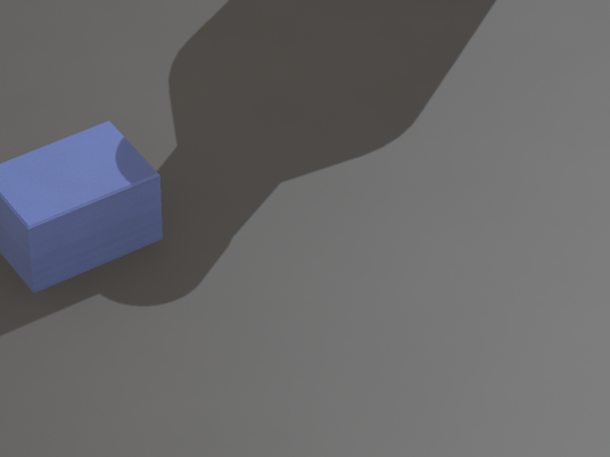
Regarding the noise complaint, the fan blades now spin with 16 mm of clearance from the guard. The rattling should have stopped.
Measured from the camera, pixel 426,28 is 849 mm away.
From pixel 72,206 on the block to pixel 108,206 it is 13 mm.
